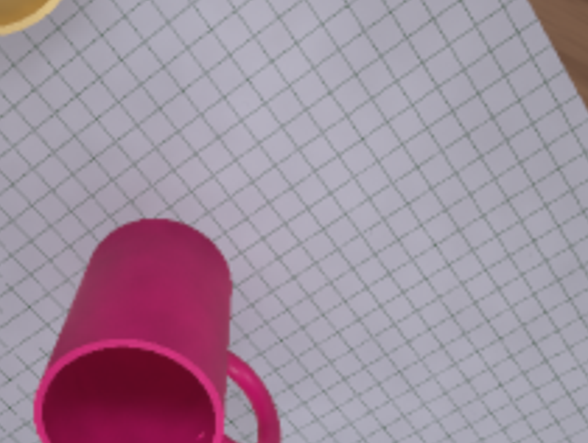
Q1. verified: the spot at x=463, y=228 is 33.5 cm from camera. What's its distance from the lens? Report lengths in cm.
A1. 33.5cm

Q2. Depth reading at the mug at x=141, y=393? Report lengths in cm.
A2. Approximately 31.4cm

